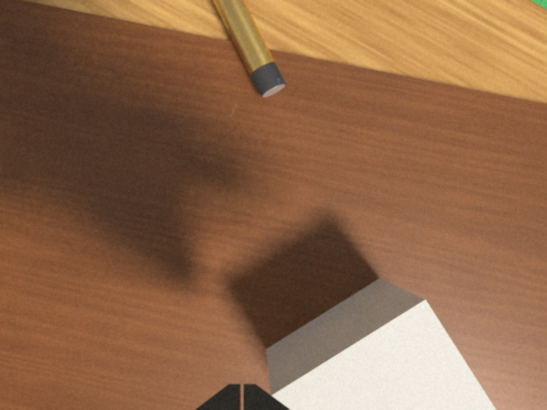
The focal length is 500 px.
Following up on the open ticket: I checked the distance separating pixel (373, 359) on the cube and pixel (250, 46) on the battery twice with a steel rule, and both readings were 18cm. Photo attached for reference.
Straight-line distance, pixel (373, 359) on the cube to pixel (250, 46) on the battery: 18cm.
